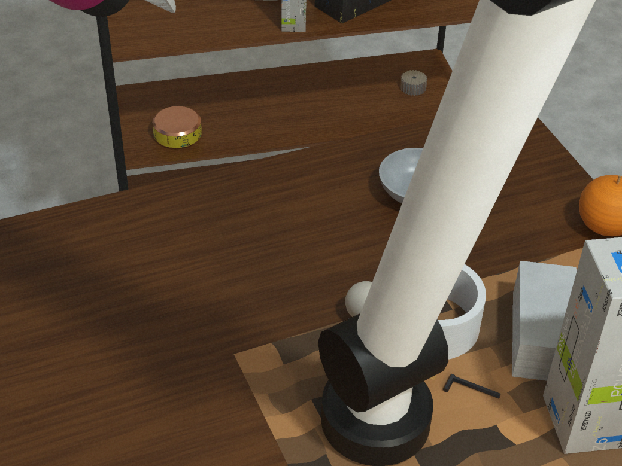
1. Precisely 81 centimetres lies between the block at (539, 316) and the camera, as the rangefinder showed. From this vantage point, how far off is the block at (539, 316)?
81 centimetres
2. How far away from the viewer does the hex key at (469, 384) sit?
80.4 centimetres
